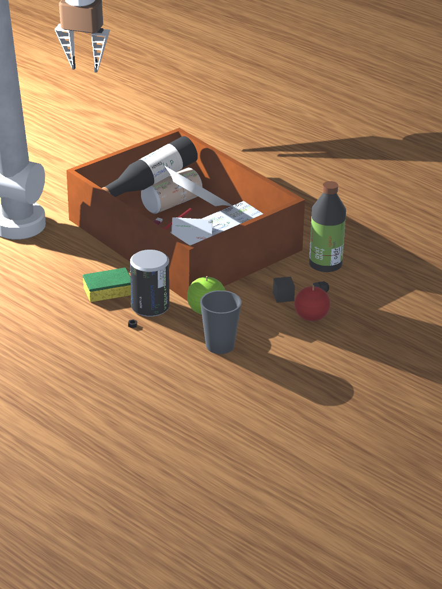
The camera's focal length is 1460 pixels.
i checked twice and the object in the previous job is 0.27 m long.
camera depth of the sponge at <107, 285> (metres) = 2.82
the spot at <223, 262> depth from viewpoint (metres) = 2.84
